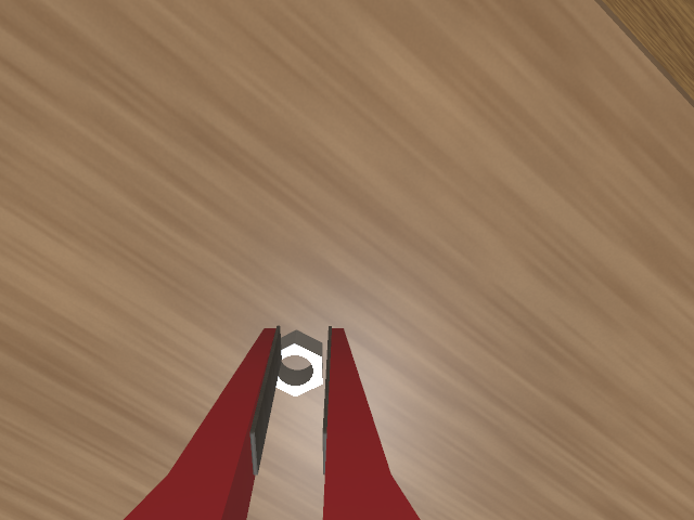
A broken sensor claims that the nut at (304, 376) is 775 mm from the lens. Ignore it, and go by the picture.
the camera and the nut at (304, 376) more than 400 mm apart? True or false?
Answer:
false
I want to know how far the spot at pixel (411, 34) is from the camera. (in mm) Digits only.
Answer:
122
